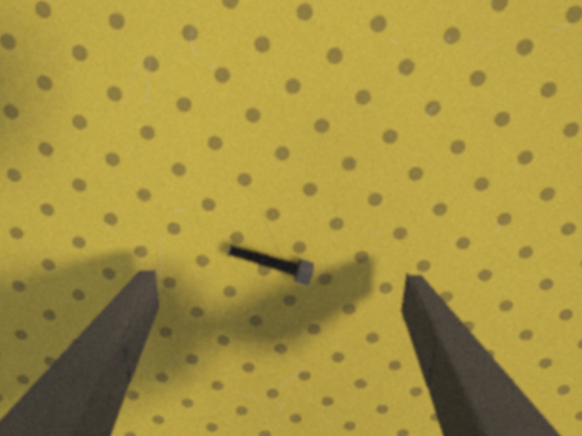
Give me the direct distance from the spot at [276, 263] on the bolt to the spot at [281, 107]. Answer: Around 5.2 centimetres.
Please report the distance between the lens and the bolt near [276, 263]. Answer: Around 15.8 centimetres.
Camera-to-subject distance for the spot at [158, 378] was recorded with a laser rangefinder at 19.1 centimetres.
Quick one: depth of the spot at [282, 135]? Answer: The depth is 14.7 centimetres.
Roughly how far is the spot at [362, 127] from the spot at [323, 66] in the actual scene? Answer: I get 2.3 centimetres.
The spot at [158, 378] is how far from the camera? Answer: Based on your figure, 19.1 centimetres.
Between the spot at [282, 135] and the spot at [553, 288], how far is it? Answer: Straight line: 11.1 centimetres.
